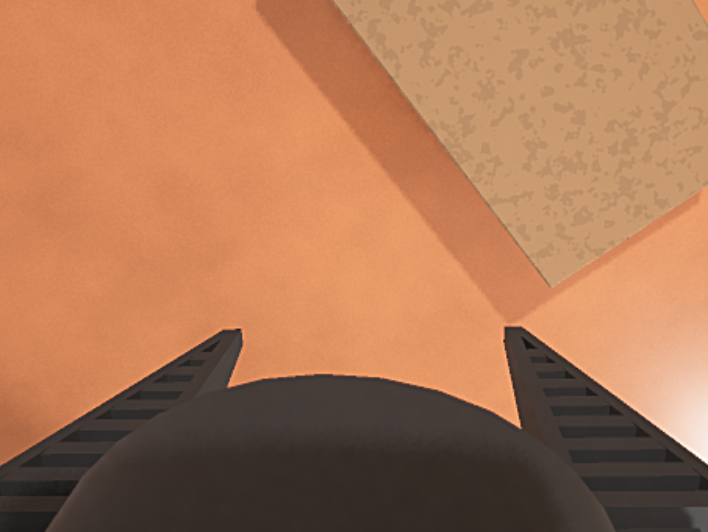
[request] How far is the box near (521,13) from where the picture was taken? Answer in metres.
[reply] Looks like 0.174 m.
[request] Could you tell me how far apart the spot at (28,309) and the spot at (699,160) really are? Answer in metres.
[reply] roughly 0.246 m
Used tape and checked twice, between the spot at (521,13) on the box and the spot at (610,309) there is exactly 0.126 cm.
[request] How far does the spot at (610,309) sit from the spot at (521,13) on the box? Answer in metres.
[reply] I think there's been a mix-up: it looks like 0.126 m, not 0.126 cm.
